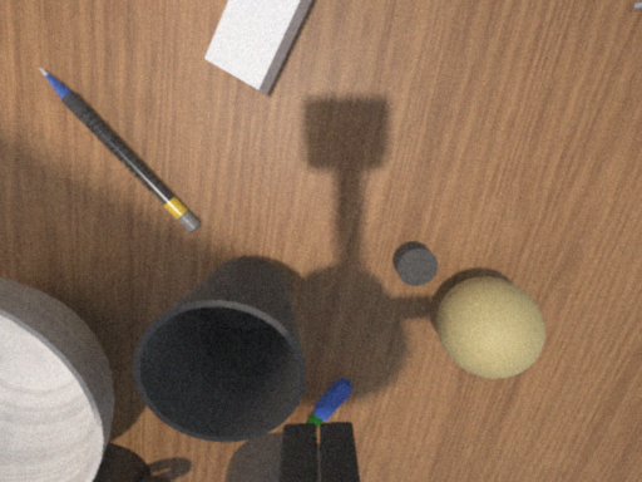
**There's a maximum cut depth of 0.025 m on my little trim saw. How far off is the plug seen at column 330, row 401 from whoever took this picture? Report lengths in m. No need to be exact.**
0.25 m

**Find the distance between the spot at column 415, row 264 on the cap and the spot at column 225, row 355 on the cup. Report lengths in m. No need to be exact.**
0.12 m

